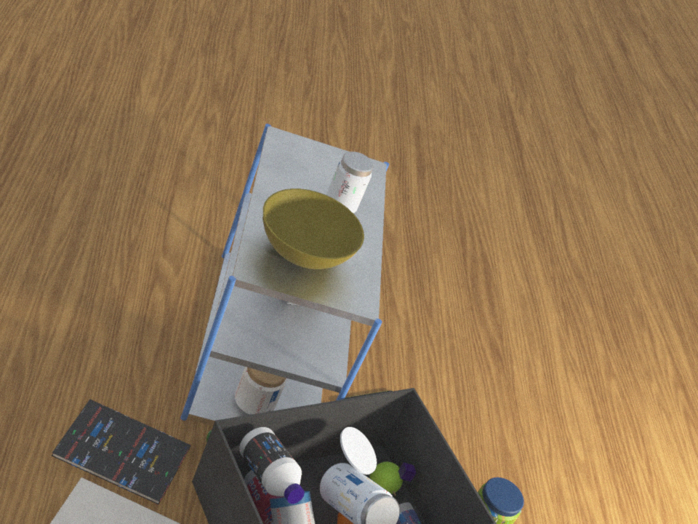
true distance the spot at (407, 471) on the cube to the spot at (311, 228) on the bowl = 0.47 m
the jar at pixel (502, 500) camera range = 1.76 m
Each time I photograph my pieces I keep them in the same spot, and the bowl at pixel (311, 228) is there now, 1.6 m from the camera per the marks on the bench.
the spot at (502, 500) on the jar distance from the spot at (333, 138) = 1.15 m
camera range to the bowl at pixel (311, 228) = 1.6 m
